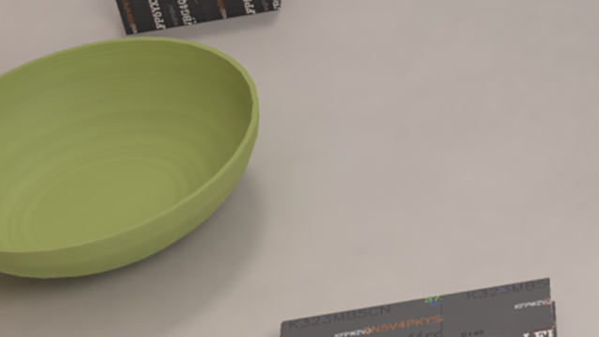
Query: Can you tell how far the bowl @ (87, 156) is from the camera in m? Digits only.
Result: 1.6
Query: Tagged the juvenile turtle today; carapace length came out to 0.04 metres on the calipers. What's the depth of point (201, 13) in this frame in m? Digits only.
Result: 1.69
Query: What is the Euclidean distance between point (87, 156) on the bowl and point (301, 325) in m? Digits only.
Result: 0.22
